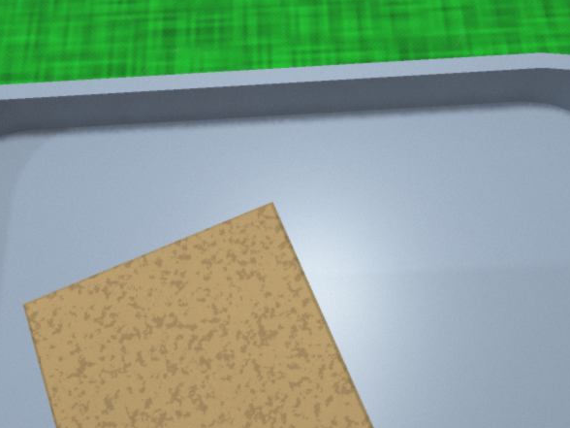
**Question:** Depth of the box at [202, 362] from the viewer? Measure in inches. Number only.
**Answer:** 4.6

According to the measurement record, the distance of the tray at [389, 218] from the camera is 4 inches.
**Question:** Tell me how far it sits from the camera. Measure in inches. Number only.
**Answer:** 4

